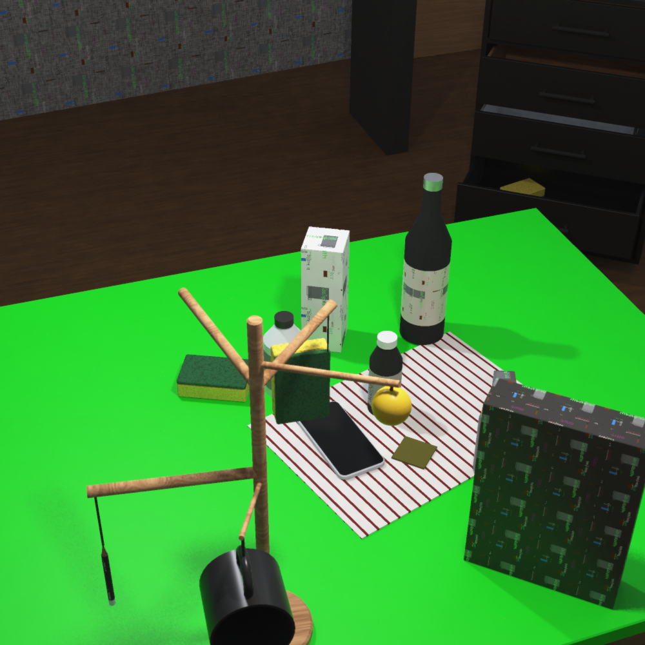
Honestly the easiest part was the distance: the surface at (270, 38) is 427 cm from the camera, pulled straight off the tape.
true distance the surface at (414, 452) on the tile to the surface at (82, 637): 55 cm
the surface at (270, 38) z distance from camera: 427 cm
